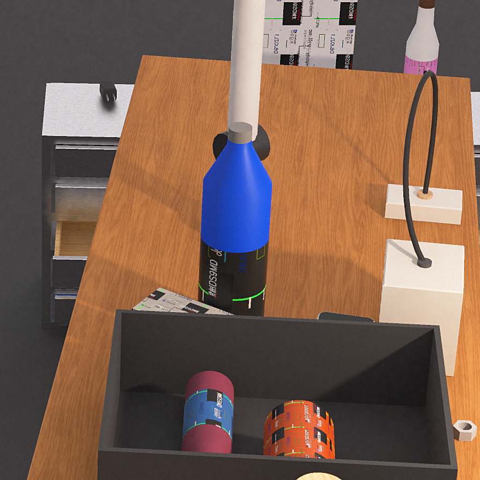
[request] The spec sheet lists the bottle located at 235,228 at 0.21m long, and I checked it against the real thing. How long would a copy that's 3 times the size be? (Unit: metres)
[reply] 0.63
